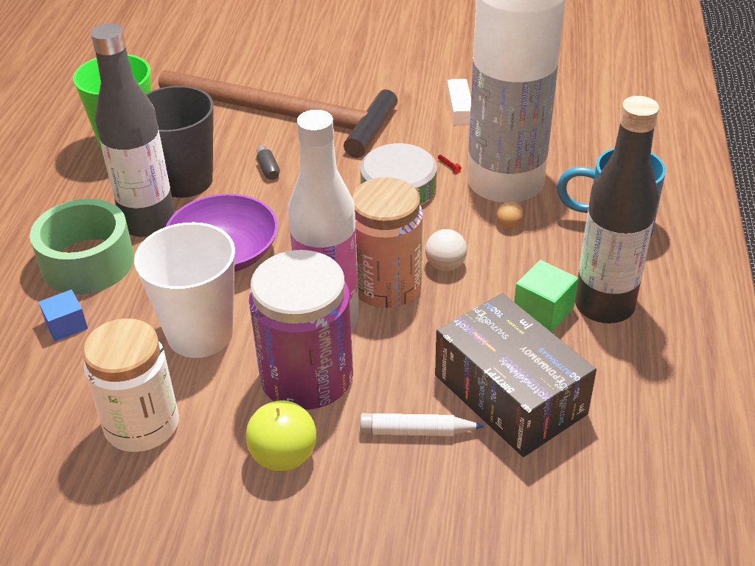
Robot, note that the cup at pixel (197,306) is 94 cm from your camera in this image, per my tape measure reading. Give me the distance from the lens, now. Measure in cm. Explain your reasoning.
Depth = 94.0 cm (as stated)
There's nothing to calculate: the depth is 94.0 cm.
